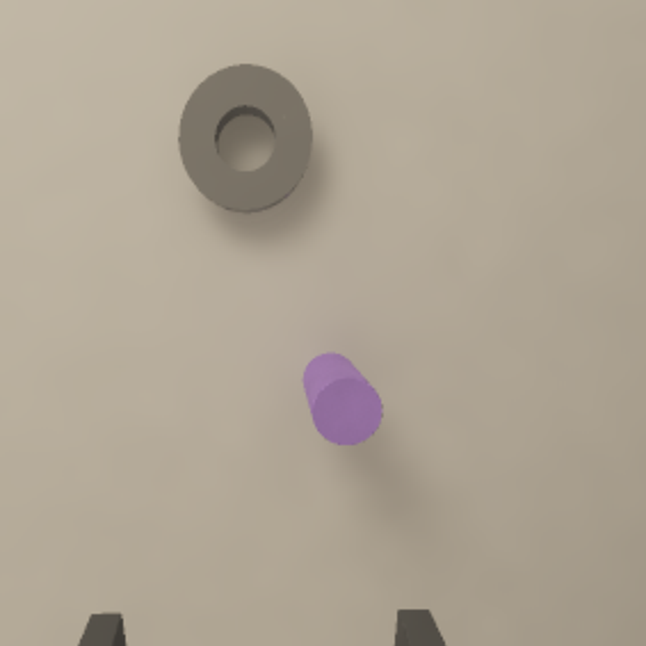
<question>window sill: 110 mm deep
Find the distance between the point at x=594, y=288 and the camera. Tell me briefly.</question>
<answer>Roughly 373 mm.</answer>
